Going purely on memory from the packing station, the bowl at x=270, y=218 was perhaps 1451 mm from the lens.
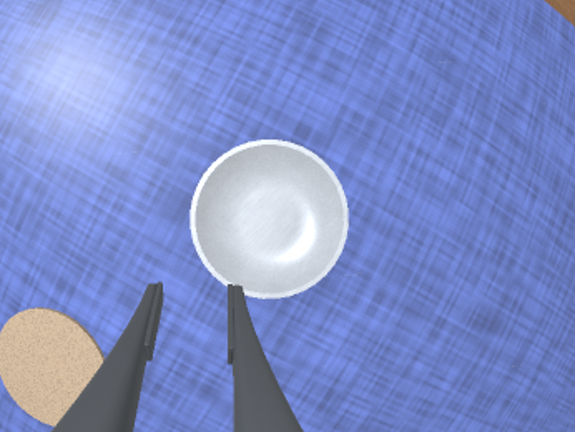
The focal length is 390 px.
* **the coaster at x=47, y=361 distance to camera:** 227 mm
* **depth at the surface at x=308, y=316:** 248 mm
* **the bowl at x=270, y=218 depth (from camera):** 242 mm
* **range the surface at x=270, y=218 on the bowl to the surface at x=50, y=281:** 159 mm
